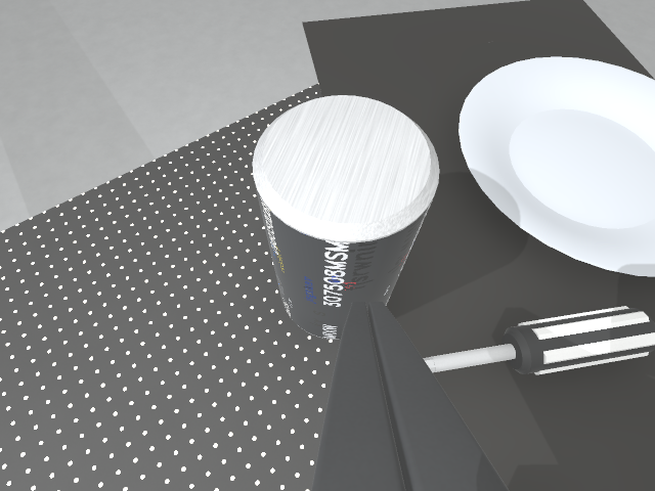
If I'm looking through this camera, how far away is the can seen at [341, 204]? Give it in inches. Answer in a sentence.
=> In camera coordinates, the can seen at [341, 204] has a depth of 4.8 in.
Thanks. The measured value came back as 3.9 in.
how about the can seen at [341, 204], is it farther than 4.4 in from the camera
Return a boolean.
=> false
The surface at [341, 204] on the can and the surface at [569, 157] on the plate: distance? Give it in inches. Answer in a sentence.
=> The distance from the surface at [341, 204] on the can to the surface at [569, 157] on the plate is 8 in.
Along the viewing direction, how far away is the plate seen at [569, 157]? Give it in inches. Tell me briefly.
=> The plate seen at [569, 157] sits 9.3 in from the camera.
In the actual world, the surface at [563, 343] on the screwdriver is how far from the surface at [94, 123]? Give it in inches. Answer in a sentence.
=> The 3D distance between the surface at [563, 343] on the screwdriver and the surface at [94, 123] comes to 55.9 in.
